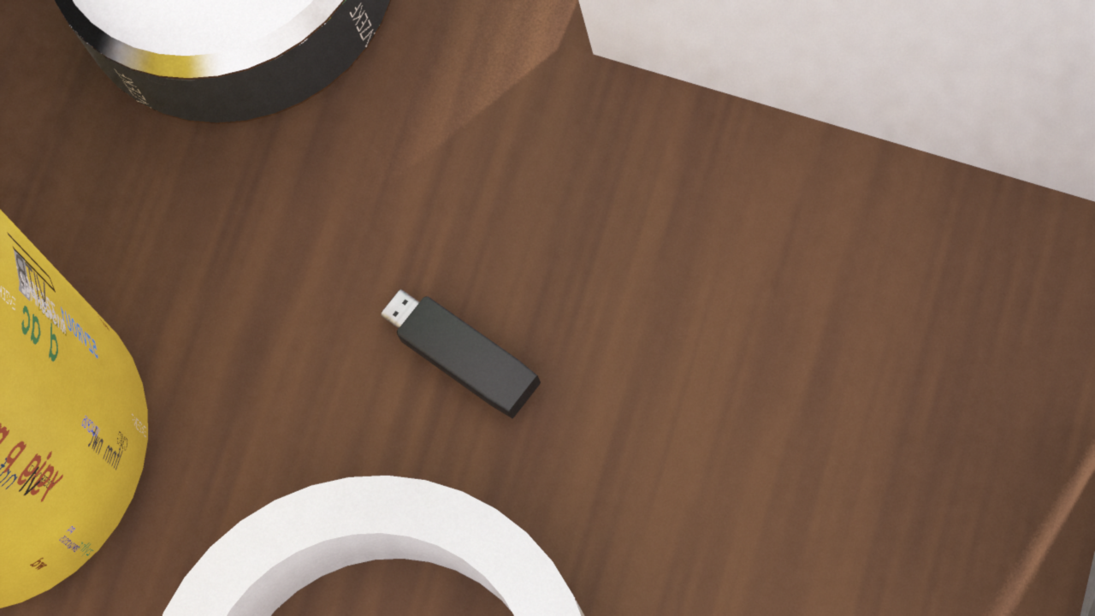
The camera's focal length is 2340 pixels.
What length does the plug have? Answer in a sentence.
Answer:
My estimate is 4.3 cm.
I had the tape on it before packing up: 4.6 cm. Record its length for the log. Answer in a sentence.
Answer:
It's 4.6 cm.
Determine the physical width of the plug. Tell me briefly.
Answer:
1.3 cm wide.
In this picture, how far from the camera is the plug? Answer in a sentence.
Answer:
It's 60.1 cm away.
